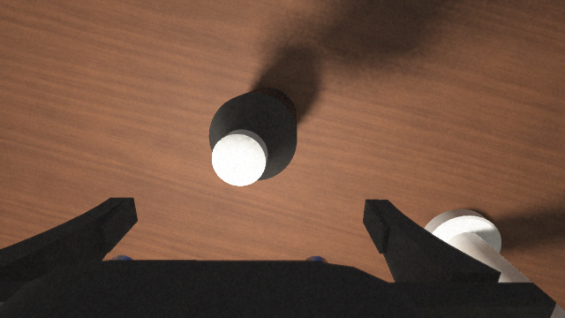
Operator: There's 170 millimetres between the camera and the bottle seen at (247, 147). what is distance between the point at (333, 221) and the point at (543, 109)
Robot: 302 millimetres
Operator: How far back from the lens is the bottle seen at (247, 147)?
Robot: 170 millimetres
